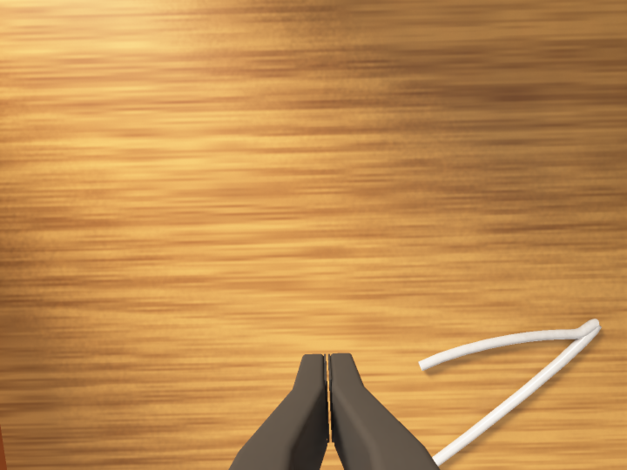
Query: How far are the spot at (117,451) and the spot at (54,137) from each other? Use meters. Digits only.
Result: 0.231
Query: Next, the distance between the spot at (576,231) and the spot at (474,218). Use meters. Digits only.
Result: 0.071
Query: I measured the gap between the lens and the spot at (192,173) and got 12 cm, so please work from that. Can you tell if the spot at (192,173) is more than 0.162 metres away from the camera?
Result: no
